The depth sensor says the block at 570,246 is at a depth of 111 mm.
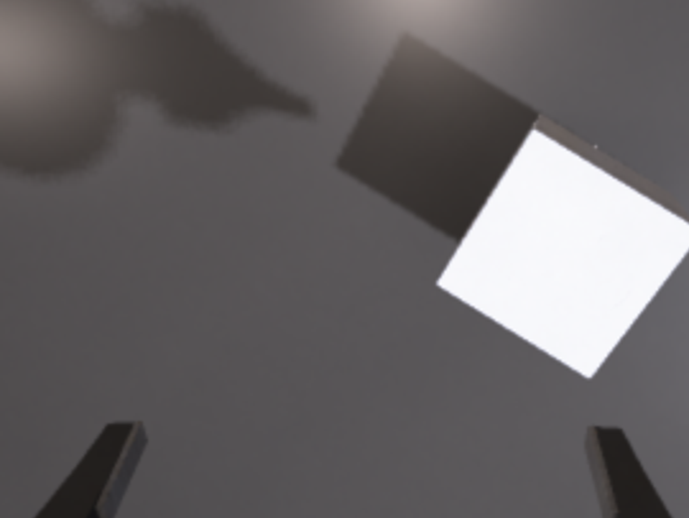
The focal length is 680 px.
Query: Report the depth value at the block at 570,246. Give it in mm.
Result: 111 mm
